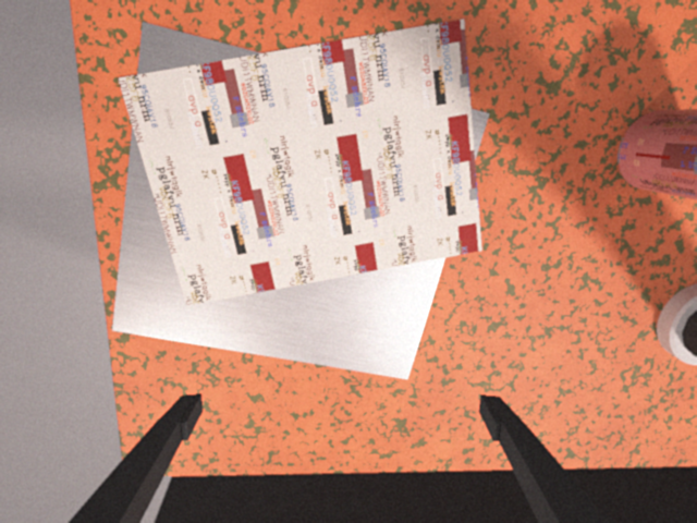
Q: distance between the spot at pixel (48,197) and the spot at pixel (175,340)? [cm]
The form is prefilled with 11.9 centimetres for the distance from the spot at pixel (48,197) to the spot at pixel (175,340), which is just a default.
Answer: Approximately 108.9 centimetres
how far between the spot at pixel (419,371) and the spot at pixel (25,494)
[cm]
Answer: Approximately 173.8 centimetres
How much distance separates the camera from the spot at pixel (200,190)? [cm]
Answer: Approximately 40.9 centimetres
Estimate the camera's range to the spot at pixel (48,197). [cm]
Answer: Approximately 126.8 centimetres
